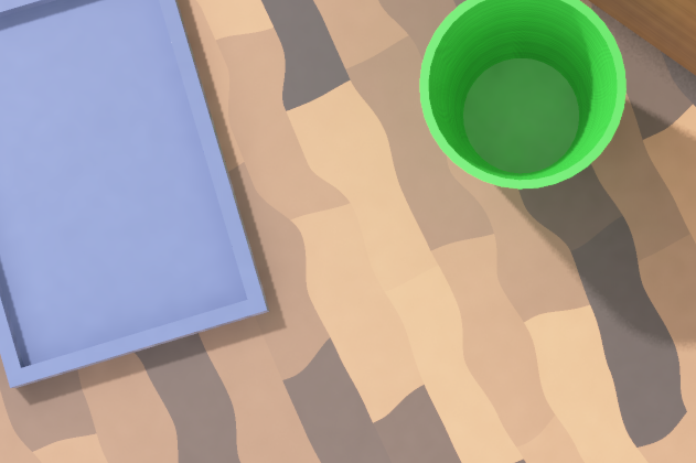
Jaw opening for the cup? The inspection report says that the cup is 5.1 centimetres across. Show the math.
Real size = 5.1 cm (as stated)
No estimate is needed, so the answer is 5.1 cm.
